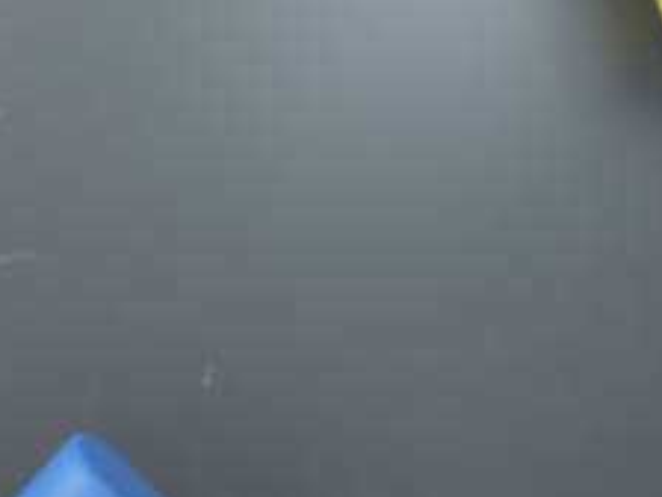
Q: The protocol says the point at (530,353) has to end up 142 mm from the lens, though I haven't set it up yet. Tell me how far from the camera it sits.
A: About 170 mm
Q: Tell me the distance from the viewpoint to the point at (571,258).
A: About 174 mm
